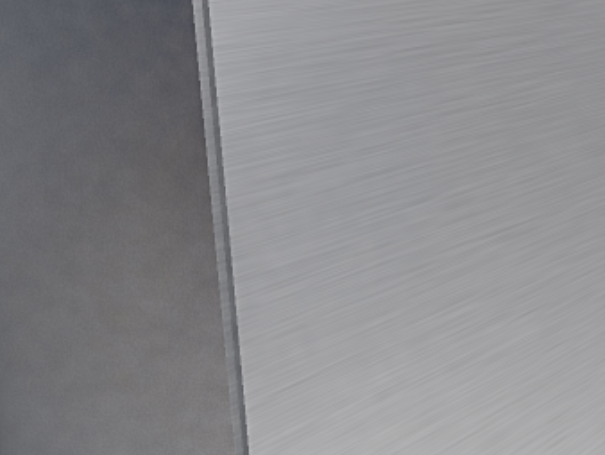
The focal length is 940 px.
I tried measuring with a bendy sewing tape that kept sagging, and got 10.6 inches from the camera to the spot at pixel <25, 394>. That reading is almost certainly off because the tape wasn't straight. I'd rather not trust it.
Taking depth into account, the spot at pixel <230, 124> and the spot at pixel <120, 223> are 3.1 inches apart.
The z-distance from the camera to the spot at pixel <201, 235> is 12.3 inches.
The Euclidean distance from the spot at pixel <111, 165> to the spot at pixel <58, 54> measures 2 inches.
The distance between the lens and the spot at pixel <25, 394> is 18.9 inches.
